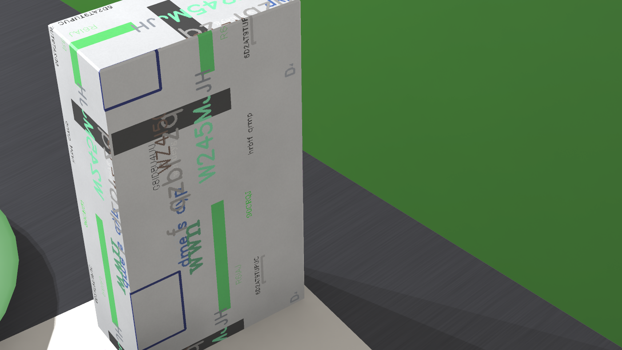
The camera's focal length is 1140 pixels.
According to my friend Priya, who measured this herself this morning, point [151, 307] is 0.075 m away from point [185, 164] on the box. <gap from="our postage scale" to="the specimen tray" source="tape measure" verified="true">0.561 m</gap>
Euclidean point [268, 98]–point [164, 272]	0.092 m
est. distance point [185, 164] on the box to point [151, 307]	0.075 m
